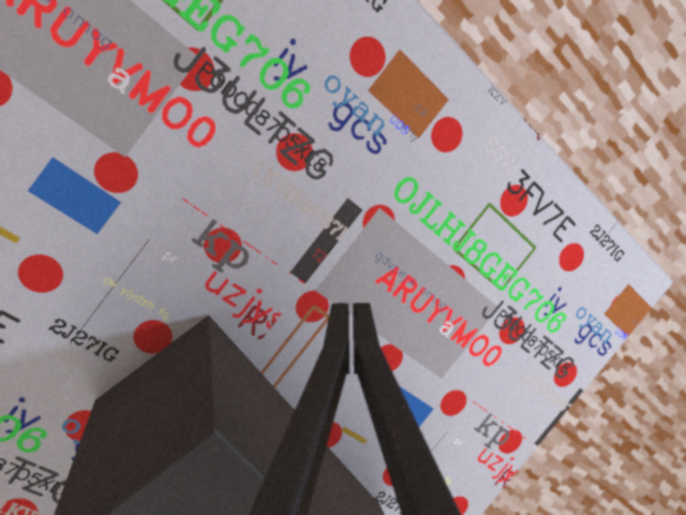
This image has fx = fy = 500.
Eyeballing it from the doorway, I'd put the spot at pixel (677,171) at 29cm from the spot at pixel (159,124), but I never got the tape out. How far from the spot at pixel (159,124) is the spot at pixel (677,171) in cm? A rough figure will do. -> Around 163cm
